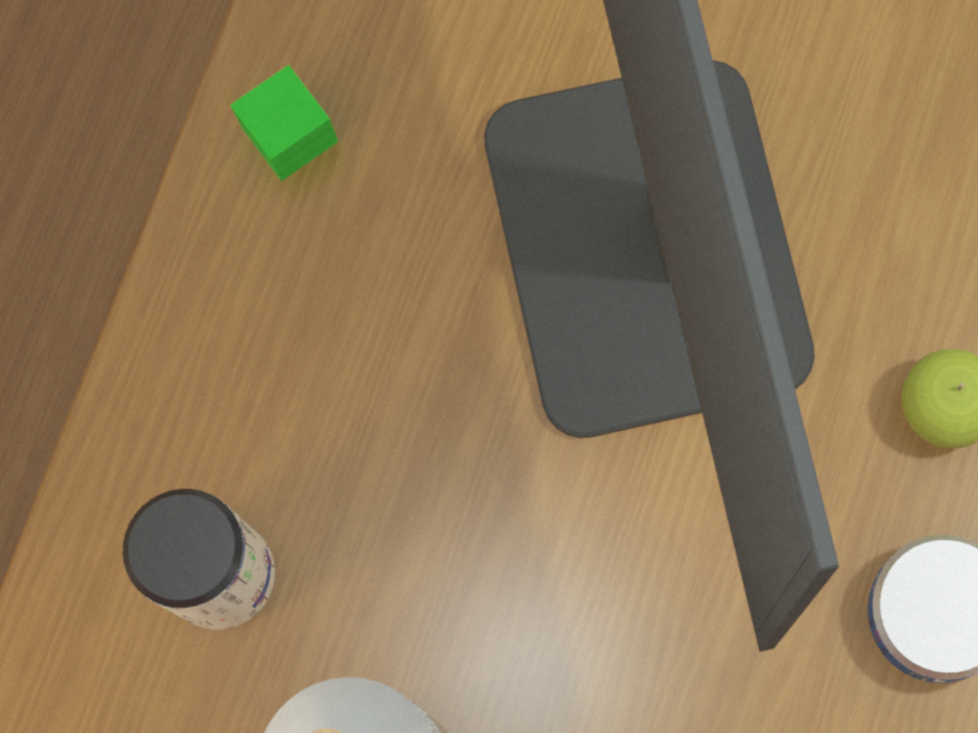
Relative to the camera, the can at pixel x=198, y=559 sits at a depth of 117cm.
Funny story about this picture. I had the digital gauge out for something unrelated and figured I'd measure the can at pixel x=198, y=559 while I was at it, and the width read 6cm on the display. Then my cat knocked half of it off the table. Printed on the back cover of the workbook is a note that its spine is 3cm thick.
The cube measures 4cm across.
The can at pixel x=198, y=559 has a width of 6cm.
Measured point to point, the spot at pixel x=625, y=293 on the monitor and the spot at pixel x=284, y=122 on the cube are 22cm apart.
